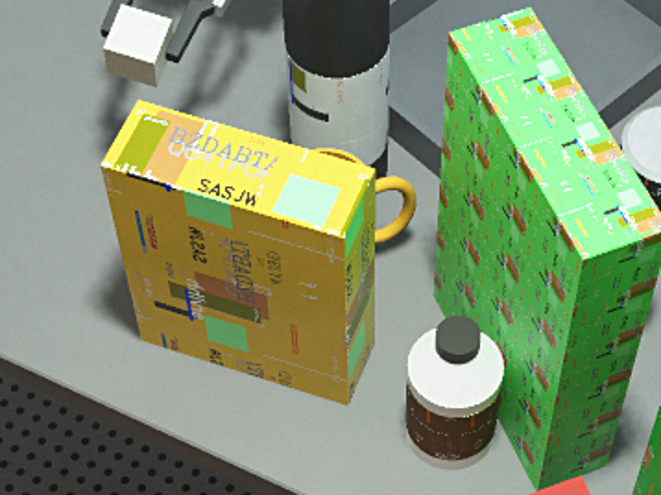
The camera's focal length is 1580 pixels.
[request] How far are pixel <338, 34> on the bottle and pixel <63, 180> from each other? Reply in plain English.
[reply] Between pixel <338, 34> on the bottle and pixel <63, 180>, the distance is 295 mm.
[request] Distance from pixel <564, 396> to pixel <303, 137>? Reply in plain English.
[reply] The Euclidean distance from pixel <303, 137> to pixel <564, 396> measures 321 mm.
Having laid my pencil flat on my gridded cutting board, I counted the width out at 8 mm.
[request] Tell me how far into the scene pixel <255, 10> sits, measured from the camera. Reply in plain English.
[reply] Pixel <255, 10> is at a depth of 1374 mm.
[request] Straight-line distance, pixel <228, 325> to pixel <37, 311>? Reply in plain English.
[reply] Straight-line distance, pixel <228, 325> to pixel <37, 311>: 170 mm.
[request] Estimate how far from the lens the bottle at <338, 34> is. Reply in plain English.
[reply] The scene depth at the bottle at <338, 34> is 1098 mm.
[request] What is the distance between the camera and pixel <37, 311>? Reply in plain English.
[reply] The camera sees pixel <37, 311> at a depth of 1204 mm.
